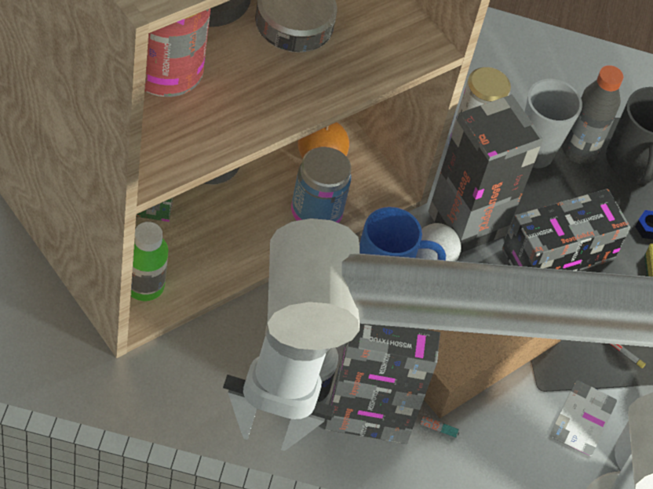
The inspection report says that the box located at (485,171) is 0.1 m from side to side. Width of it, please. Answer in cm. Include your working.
Actual size = 10.0 cm (as stated)
So the width is 10.0 cm.
